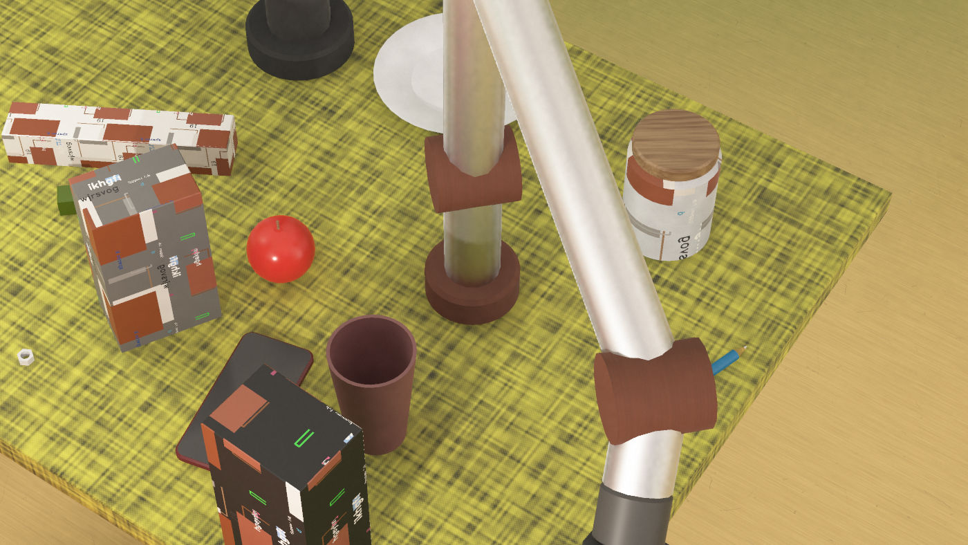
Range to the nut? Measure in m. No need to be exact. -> 1.6
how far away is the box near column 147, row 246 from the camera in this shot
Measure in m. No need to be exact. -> 1.5
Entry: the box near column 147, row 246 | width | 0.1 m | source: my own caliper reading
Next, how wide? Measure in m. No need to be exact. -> 0.1
